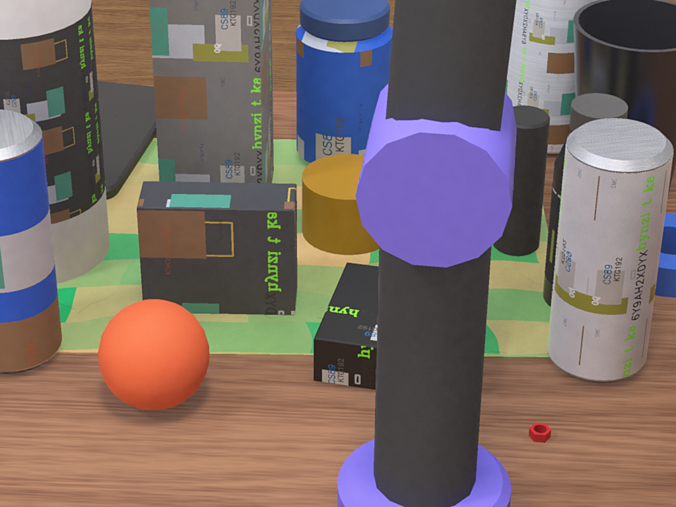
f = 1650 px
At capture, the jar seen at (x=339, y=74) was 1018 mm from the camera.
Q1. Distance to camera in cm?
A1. 101.8cm.

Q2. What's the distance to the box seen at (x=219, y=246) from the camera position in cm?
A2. About 89.9cm.

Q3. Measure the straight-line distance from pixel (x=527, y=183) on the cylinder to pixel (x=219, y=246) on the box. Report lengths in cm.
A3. About 18.5cm.

